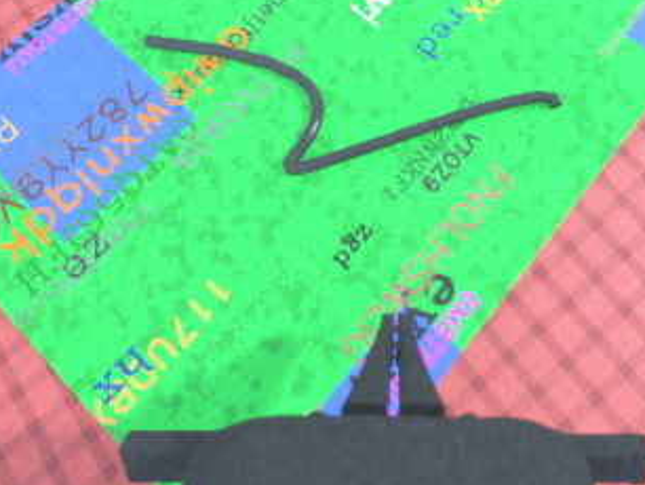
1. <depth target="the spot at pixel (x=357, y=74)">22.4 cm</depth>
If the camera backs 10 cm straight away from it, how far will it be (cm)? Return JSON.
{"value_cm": 32.4}
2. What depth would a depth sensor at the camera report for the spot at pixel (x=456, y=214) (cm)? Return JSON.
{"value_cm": 20.6}
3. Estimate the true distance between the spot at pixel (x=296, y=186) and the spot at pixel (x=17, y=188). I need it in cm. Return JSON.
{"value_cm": 12.3}
